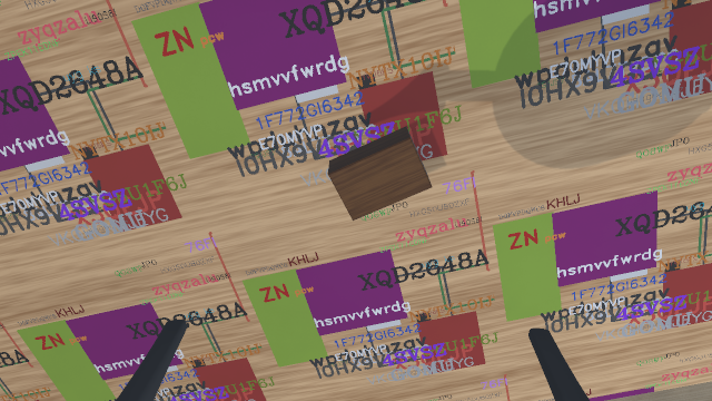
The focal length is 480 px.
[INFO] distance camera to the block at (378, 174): 238 millimeters.
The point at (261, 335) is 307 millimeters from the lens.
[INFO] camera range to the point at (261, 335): 307 millimeters.
